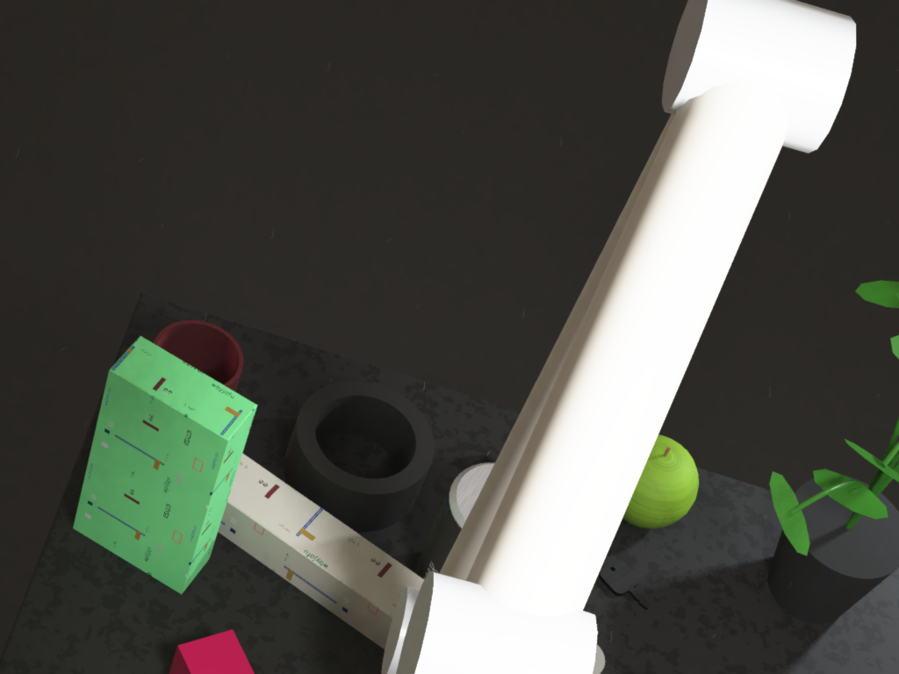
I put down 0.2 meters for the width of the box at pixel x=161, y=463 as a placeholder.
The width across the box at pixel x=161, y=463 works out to 0.1 meters.
